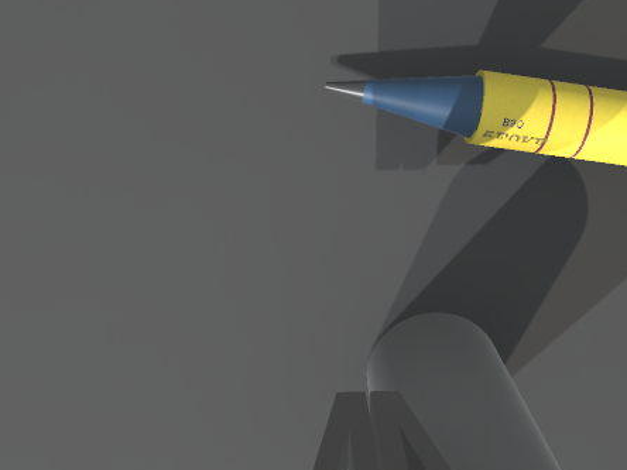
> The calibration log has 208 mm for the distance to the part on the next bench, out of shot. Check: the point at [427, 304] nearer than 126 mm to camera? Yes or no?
no
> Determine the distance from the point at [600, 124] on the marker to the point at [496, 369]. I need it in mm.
45 mm
